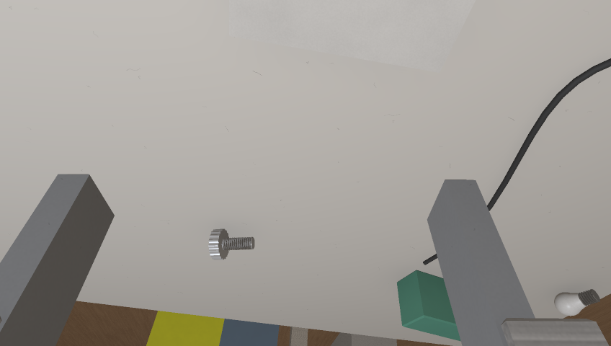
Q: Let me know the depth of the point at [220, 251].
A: ~334 millimetres
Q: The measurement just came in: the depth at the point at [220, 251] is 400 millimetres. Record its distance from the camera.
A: 400 millimetres
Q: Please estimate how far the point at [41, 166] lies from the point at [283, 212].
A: ~244 millimetres
